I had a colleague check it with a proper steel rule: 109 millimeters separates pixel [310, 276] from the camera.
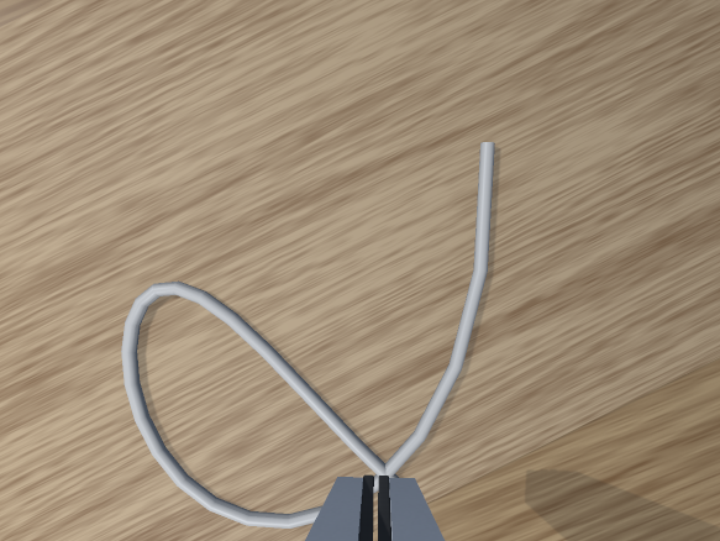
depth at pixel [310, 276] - 109 millimeters
